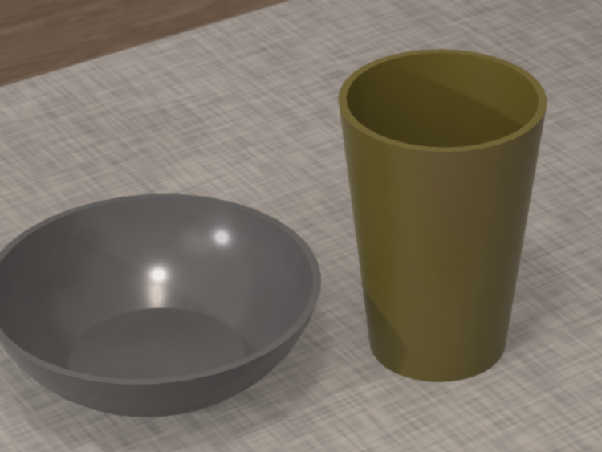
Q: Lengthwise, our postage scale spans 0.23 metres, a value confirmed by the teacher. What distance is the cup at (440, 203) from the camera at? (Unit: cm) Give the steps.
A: Physical size ≈ 12.3 cm
Endpoints: (397, 372), (451, 50)
Size in the image = √((451 − 397)² + (372 − 50)²) = 326 px
Focal length ≈ 2220 px
Depth = focal length × physical size / size in the image = 2220 × 12.3 / 326 = 83.8 cm
